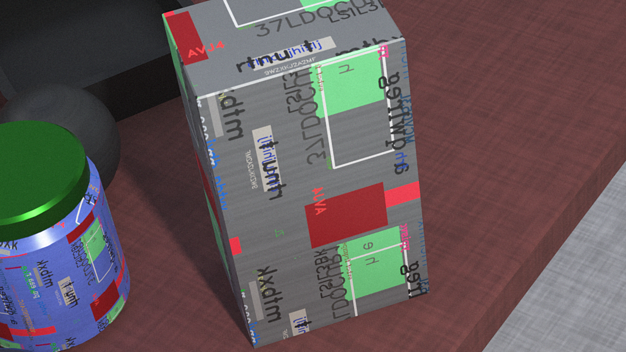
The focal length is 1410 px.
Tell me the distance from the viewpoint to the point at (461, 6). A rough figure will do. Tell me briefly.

In camera coordinates, the point at (461, 6) has a depth of 36 inches.

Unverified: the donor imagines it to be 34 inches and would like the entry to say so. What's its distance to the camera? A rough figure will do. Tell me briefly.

The distance between the lens and the point at (461, 6) is 36 inches.

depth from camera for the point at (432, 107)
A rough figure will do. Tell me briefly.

The depth of the point at (432, 107) is 33 inches.

